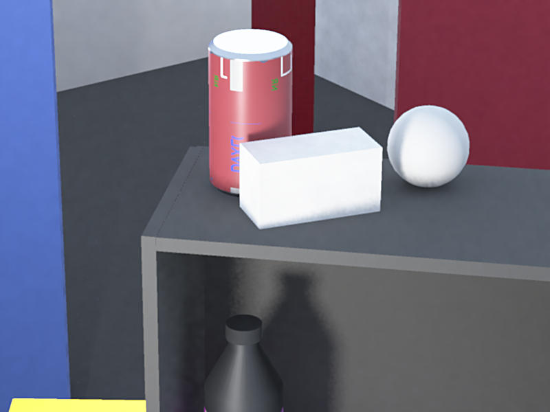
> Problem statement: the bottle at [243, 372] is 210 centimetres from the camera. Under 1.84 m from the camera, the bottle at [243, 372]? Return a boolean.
False
